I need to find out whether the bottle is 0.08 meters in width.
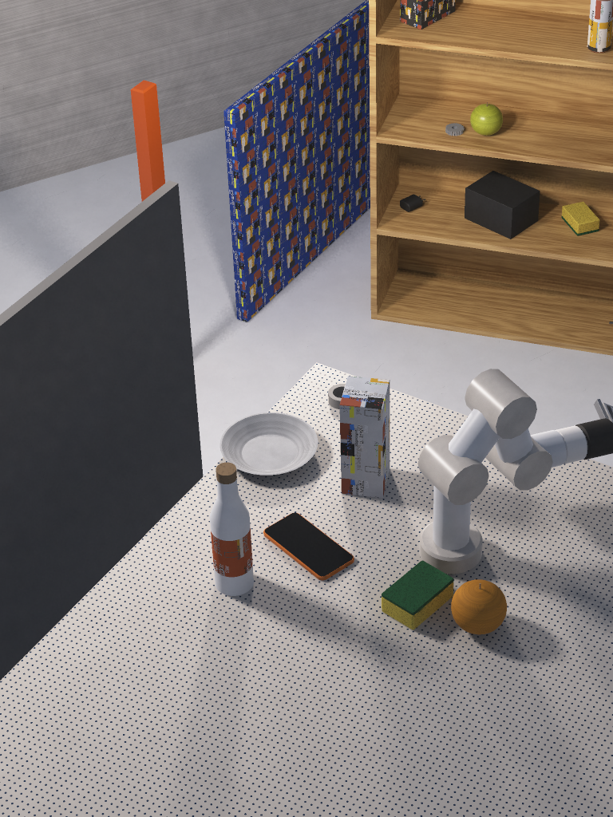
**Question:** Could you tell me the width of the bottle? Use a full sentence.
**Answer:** Width-wise, the bottle comes in at 0.06 meters.

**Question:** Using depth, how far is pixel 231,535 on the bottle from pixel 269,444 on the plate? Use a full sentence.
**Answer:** The straight-line distance between pixel 231,535 on the bottle and pixel 269,444 on the plate is 0.38 meters.

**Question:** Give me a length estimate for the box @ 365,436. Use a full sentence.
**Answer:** Along its longest axis, the box @ 365,436 measures 0.2 meters.

